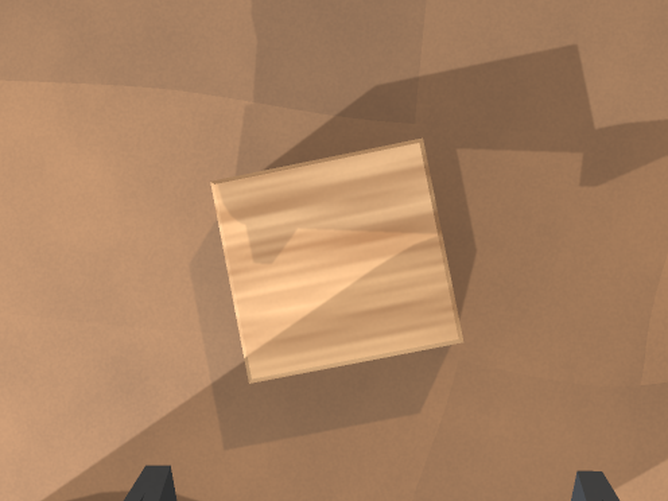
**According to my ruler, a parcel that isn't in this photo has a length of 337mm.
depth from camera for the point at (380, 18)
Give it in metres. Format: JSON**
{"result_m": 0.175}

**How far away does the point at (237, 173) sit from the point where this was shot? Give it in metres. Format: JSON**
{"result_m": 0.177}

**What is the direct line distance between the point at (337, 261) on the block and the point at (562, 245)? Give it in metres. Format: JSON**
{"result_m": 0.053}

